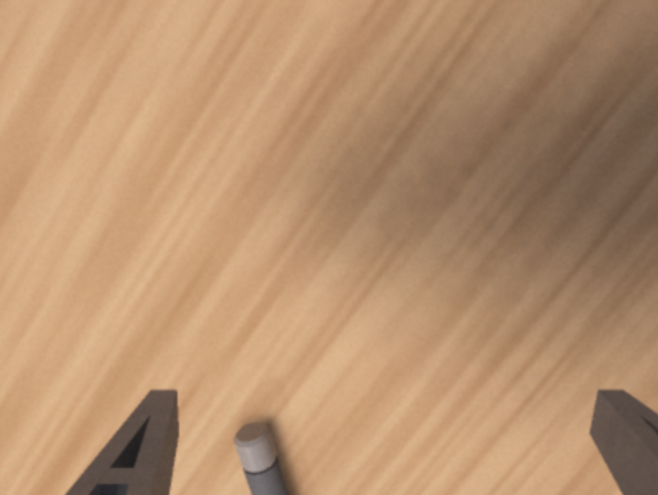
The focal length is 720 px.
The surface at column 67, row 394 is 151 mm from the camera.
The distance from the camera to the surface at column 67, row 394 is 151 mm.
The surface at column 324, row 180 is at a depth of 140 mm.
